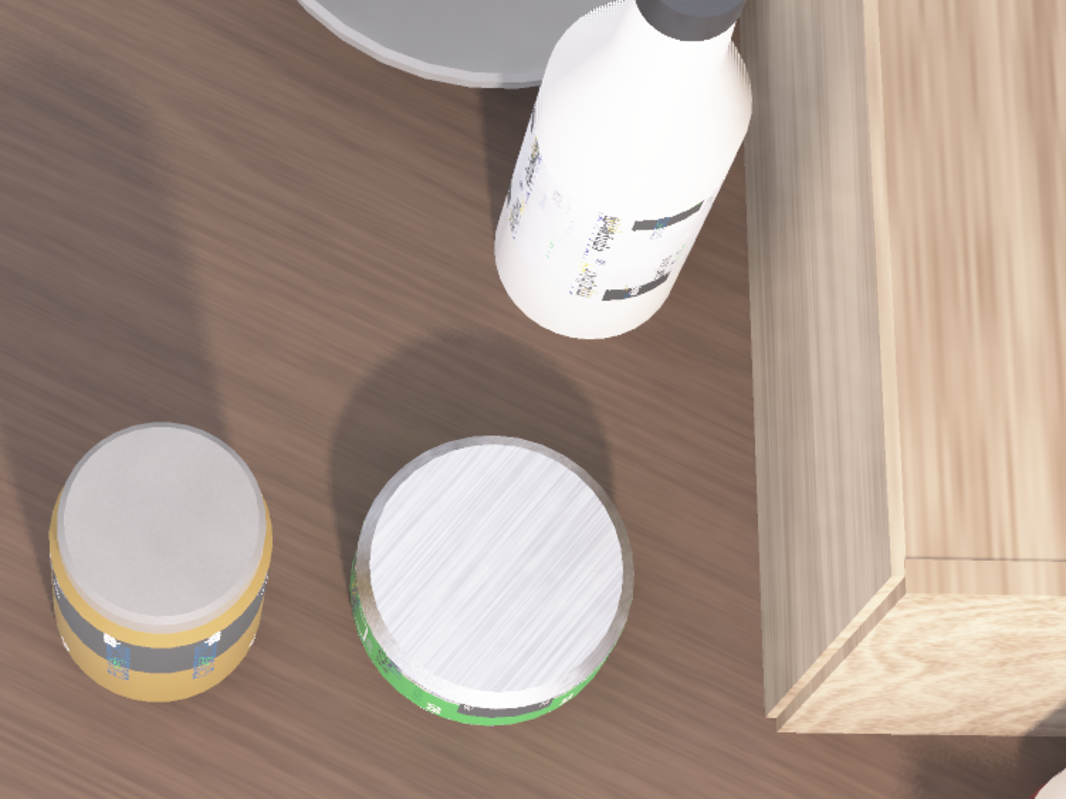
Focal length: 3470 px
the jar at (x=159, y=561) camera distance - 97 centimetres
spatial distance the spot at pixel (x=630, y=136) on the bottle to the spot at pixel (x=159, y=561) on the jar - 18 centimetres
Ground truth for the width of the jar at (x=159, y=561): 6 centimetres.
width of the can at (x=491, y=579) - 8 centimetres
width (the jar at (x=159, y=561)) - 6 centimetres
